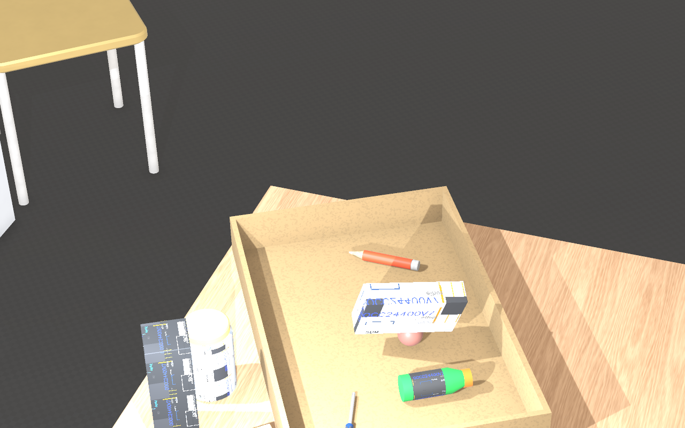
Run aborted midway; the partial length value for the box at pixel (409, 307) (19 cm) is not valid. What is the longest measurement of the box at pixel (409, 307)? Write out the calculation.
Distance from the camera ~ 235.9 cm
Edges: (353, 309), (465, 305)
Size in pixels = sqrt((465 - 353)**2 + (309 - 305)**2) = 112 px
Focal length ~ 1470 px
Physical size = distance from the camera * size in pixels / focal length = 235.9 * 112 / 1470 = 18.0 cm
